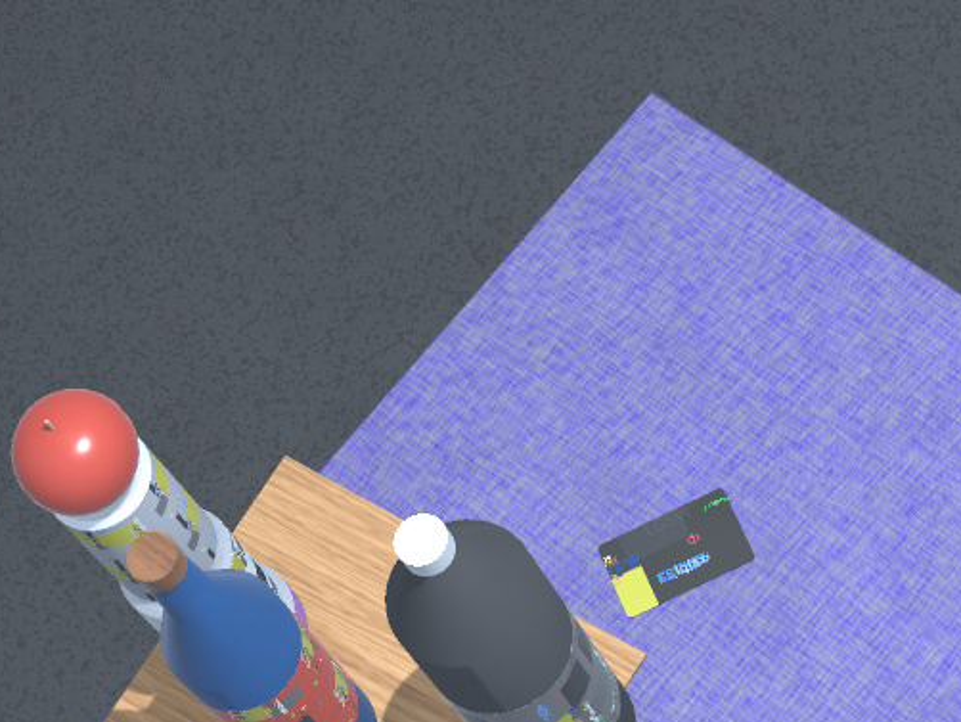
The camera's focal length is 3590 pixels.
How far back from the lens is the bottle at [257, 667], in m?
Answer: Close to 2.07m.
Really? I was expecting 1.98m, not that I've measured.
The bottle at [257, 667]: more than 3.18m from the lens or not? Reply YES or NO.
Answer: NO.
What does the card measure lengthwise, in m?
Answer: 0.08m, roughly.
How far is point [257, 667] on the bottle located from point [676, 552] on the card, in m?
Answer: Straight line: 0.31m.
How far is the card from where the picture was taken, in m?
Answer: Depth: 2.21m.
